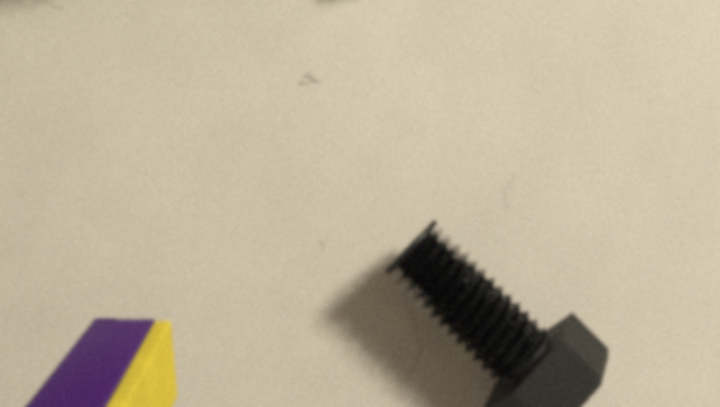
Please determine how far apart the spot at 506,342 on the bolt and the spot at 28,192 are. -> 8.1 cm
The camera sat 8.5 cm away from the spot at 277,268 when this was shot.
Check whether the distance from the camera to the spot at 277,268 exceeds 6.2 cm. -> yes
